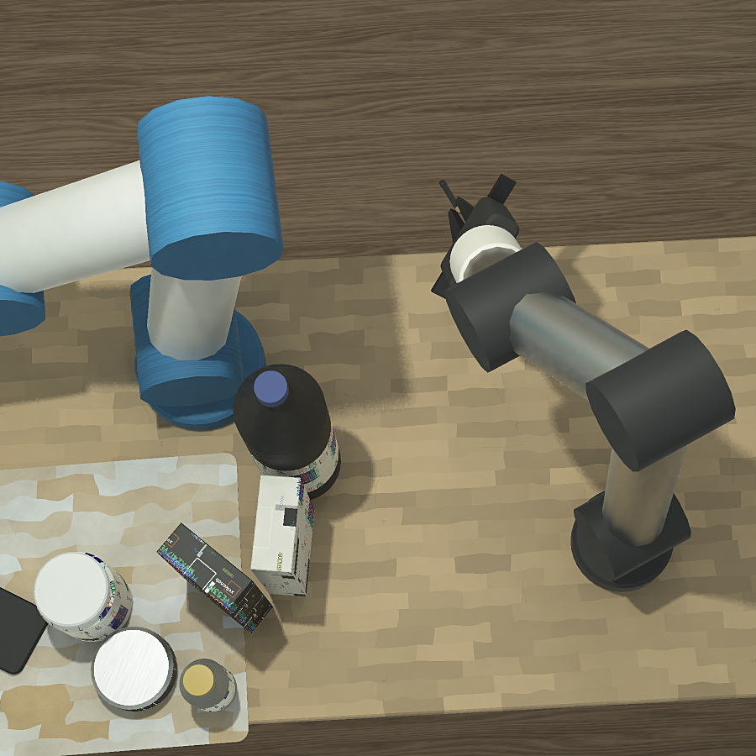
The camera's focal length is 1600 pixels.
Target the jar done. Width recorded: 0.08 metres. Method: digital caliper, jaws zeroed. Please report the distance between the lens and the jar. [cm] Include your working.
Real span ≈ 8.0 cm (from the question)
Endpoints: (64, 632), (101, 559)
Span in the image = √((101 - 64)² + (632 - 559)²) = 82 px
Distance from the camera = focal length · real span / span in the image = 1600 · 8.0 / 82 = 156.1 cm
